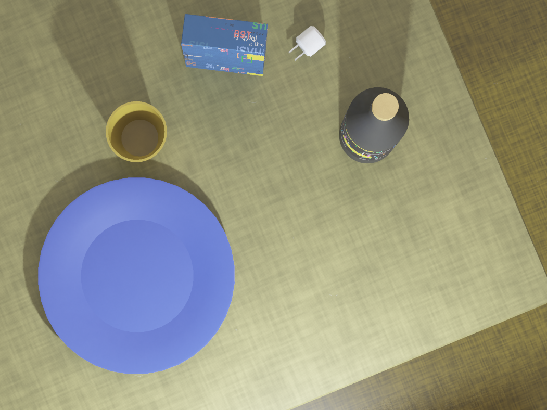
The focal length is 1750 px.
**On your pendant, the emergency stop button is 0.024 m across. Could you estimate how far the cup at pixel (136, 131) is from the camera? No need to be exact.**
approx. 2.3 m

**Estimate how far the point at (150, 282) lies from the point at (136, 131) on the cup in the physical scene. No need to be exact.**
approx. 0.2 m

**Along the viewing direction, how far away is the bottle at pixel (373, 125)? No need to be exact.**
approx. 2.1 m

